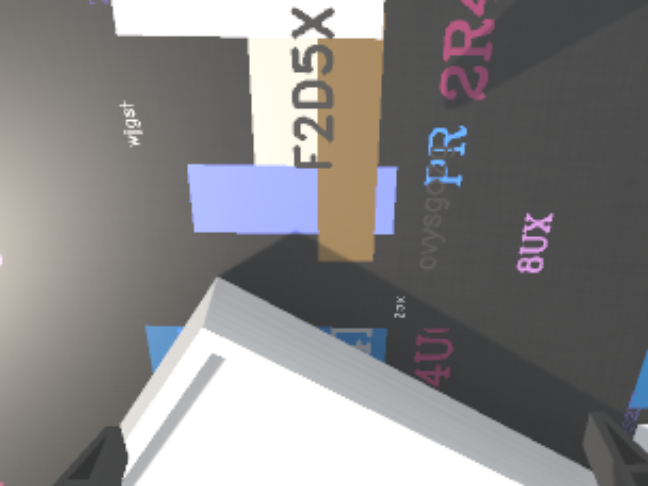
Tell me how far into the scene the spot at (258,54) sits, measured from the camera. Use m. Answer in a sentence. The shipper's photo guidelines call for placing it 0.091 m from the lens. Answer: Its depth is about 0.163 m.
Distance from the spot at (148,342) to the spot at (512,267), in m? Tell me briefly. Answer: roughly 0.112 m
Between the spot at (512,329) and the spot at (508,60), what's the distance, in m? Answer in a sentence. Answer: That's roughly 0.082 m.
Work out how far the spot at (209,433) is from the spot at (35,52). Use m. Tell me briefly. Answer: Close to 0.127 m.
